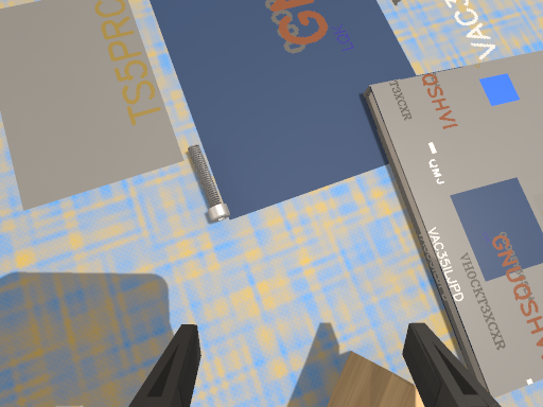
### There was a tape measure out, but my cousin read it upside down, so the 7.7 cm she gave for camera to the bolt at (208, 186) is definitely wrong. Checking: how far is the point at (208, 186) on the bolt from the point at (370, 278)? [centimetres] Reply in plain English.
As the crow flies, the point at (208, 186) on the bolt to the point at (370, 278) is 8.8cm.

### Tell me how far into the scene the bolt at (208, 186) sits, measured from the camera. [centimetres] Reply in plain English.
Measured from the camera, the bolt at (208, 186) is 15.6cm away.

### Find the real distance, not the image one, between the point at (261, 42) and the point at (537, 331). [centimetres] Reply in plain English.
The point at (261, 42) and the point at (537, 331) are 19.7cm apart.

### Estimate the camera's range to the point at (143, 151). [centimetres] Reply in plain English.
The distance between the lens and the point at (143, 151) is 16.5cm.

